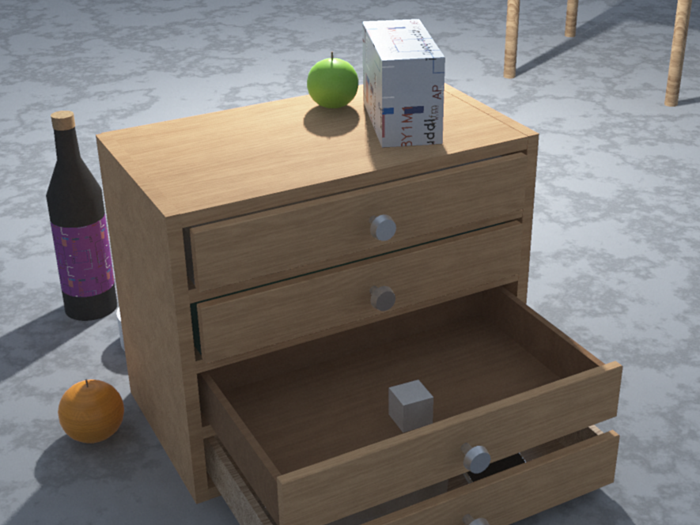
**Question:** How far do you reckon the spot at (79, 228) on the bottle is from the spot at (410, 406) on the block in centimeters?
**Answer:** About 59.4 cm, straight-line.

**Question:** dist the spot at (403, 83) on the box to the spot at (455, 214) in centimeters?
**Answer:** Around 15.5 cm, point to point.

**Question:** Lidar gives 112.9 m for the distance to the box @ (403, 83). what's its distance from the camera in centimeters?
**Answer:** Roughly 112.9 cm. The 112.9 m figure must have the wrong number or unit.

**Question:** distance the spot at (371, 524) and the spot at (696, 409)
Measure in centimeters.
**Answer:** It's about 51 cm.

